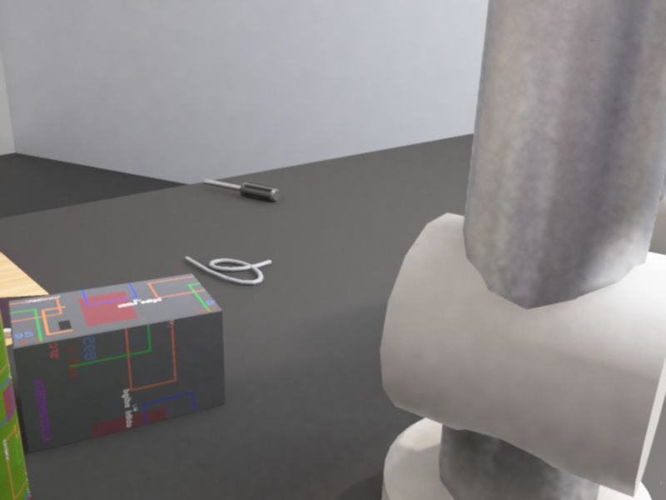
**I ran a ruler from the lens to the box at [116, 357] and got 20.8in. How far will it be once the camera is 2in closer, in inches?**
18.8

